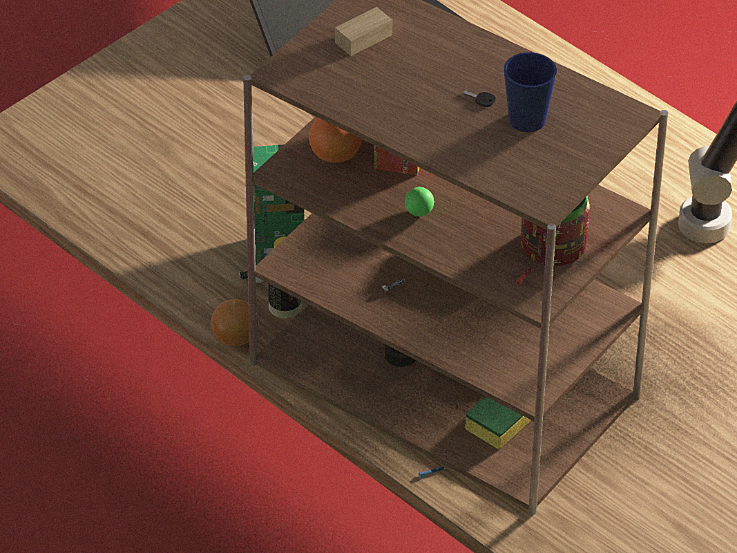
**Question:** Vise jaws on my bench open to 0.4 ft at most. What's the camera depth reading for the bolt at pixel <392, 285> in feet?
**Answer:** 15.1

